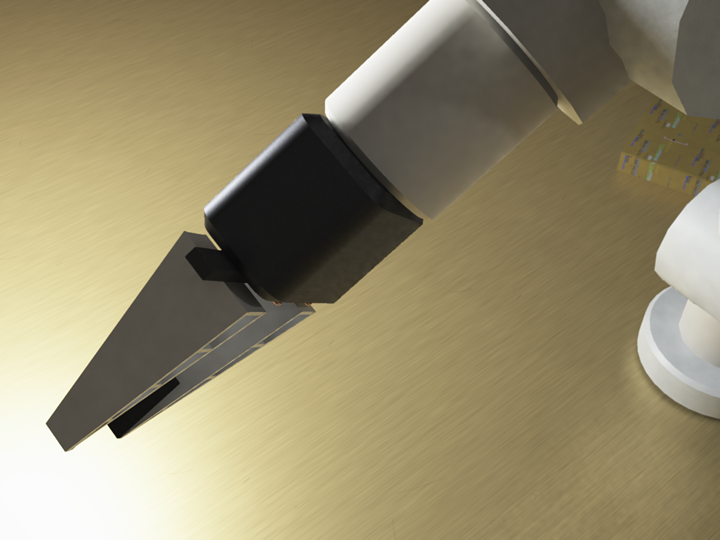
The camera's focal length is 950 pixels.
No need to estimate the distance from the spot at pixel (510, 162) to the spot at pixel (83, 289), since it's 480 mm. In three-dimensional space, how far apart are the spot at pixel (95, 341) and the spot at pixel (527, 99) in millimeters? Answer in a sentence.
In the real scene, the spot at pixel (95, 341) and the spot at pixel (527, 99) are separated by 629 mm, point to point.
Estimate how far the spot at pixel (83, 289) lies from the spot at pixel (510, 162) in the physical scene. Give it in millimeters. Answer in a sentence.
From the spot at pixel (510, 162) to the spot at pixel (83, 289) it is 480 mm.
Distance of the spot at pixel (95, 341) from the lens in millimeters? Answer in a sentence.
The spot at pixel (95, 341) sits 872 mm from the camera.
